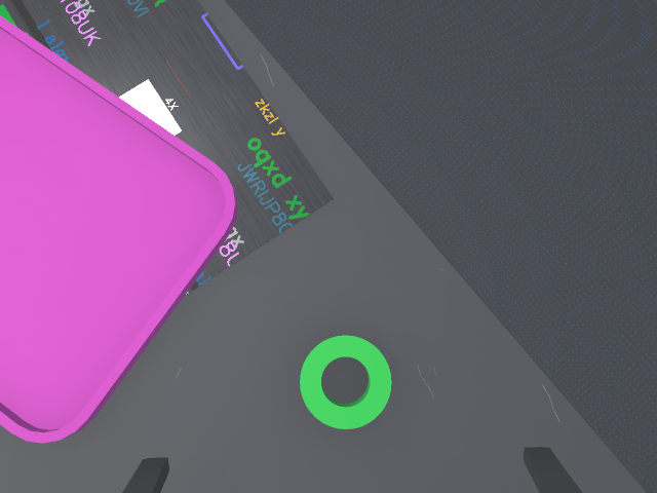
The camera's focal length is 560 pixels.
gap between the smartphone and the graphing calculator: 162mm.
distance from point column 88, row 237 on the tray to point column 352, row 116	879mm
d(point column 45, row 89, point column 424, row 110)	909mm
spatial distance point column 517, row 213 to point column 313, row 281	876mm
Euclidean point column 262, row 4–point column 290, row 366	1067mm
